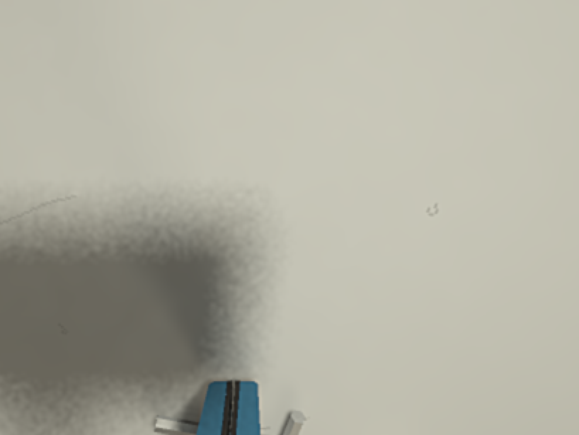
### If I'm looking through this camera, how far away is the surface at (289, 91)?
3.1 inches

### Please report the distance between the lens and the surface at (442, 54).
3 inches

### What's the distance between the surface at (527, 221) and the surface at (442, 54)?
1.7 inches

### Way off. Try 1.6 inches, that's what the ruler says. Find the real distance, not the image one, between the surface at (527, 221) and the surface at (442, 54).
1.6 inches

